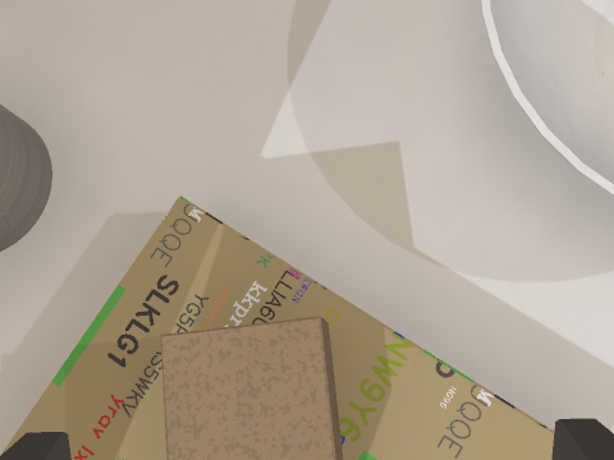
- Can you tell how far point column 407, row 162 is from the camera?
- 11.5 in
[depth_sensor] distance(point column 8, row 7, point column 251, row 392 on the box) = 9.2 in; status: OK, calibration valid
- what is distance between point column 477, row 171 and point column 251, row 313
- 4.5 in
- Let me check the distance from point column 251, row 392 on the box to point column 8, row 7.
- 9.2 in
